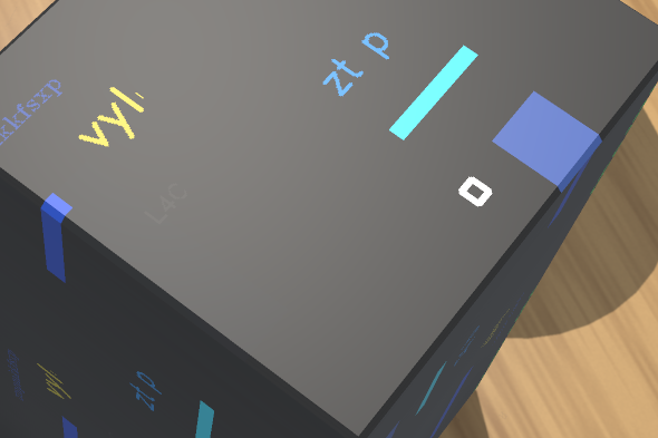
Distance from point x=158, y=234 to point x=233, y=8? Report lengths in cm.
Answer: About 3.4 cm, straight-line.
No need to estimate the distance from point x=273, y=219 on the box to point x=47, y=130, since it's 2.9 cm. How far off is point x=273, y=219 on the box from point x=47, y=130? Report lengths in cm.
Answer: No need to estimate: it's 2.9 cm.
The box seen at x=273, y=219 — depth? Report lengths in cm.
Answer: The depth is 17.3 cm.
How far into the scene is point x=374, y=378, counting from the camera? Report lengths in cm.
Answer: Depth: 16.5 cm.
